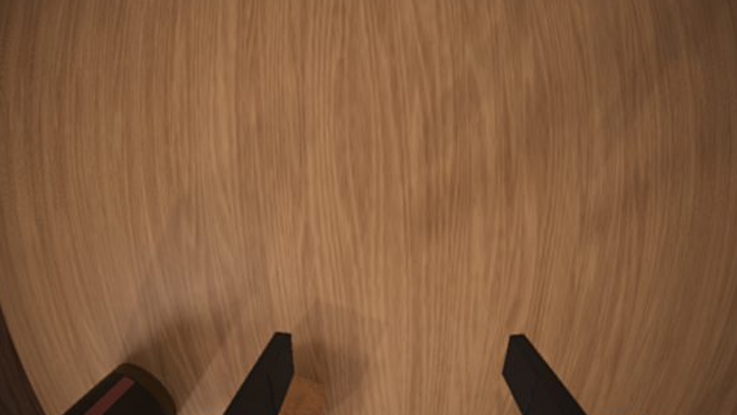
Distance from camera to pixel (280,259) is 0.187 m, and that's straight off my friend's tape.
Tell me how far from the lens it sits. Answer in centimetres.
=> The stated value is 18.7 cm.
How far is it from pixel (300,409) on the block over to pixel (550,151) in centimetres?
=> It comes to 19.6 cm.
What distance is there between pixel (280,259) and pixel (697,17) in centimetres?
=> 32.7 cm
